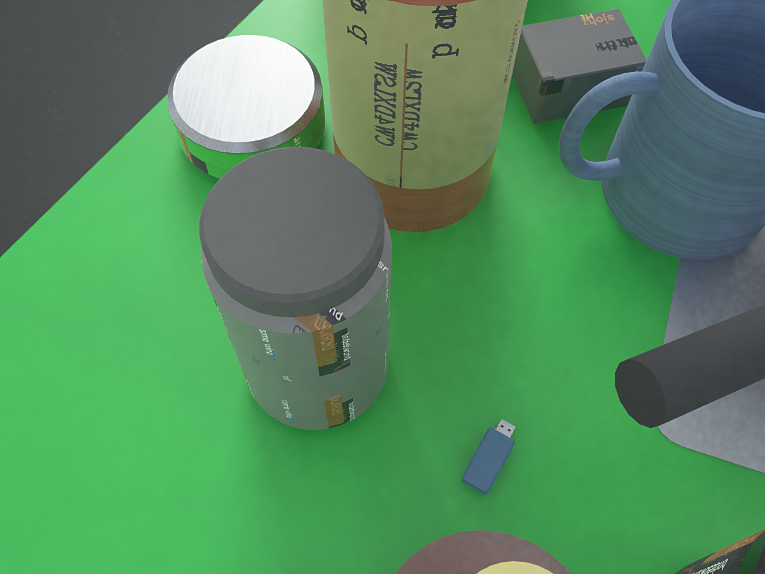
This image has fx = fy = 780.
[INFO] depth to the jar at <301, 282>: 25.7 cm
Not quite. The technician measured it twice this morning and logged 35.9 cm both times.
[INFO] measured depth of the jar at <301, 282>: 35.9 cm
